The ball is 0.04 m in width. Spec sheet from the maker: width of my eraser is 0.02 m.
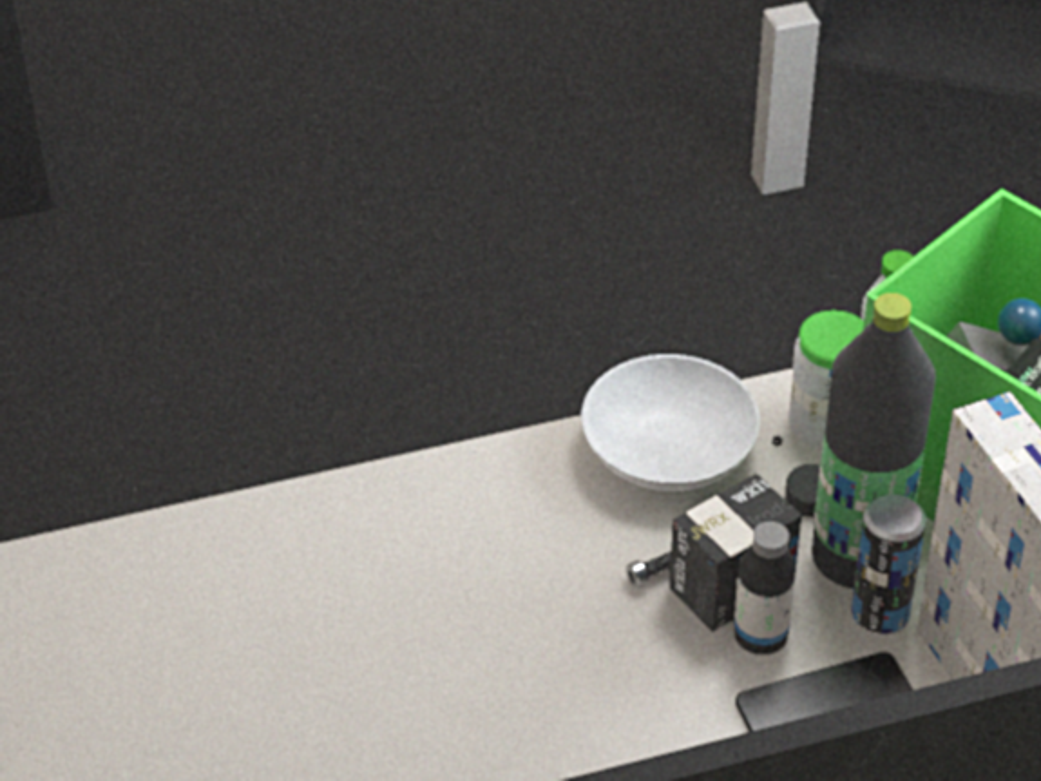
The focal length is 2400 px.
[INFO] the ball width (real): 0.04 m
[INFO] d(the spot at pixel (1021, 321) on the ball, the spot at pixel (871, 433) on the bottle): 0.22 m
